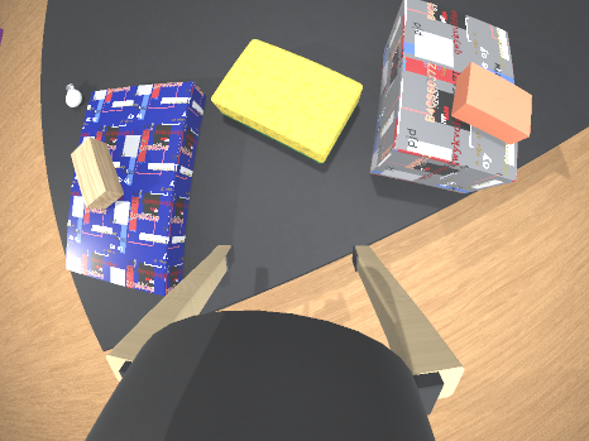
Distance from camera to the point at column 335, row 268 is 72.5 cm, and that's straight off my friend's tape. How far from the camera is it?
72.5 cm
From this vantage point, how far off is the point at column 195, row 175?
21.5 cm
